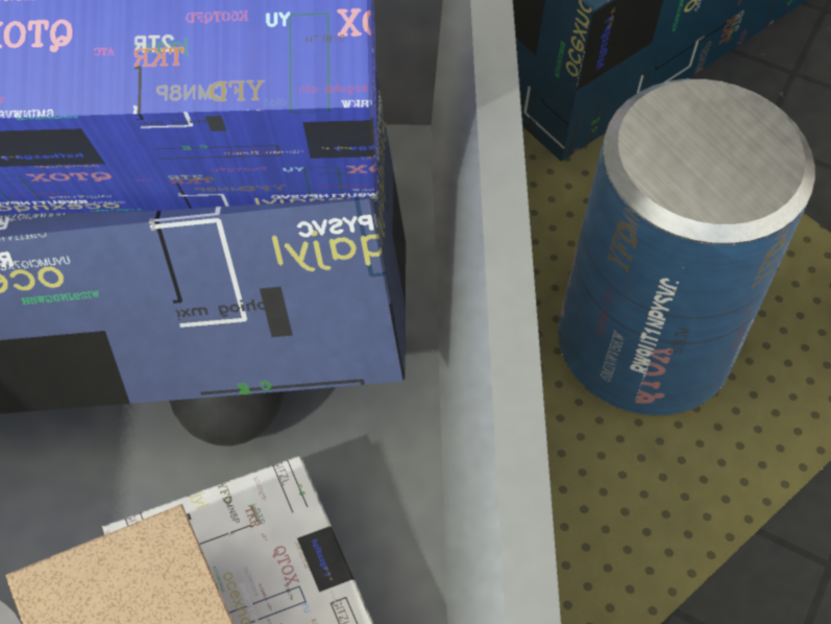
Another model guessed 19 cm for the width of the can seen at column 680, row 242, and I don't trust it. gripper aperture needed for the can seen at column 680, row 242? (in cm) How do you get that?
Distance from the camera ≈ 48.4 cm
Opposite edges: (587, 205), (767, 288)
Apparent size = √((767 - 587)² + (288 - 205)²) = 198 px
Focal length ≈ 1470 px
Real size = distance from the camera × apparent size / focal length = 48.4 × 198 / 1470 = 6.5 cm
